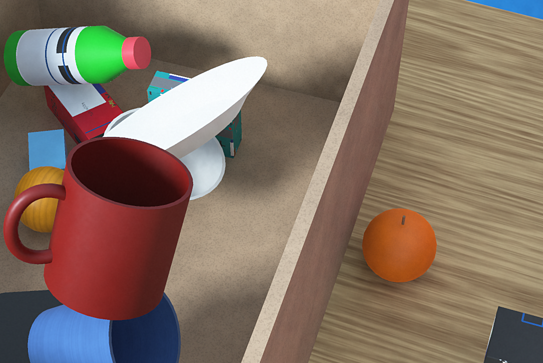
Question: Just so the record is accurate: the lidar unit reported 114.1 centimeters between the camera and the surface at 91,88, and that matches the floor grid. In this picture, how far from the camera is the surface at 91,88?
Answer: 114.1 centimeters, going by the figure you gave.

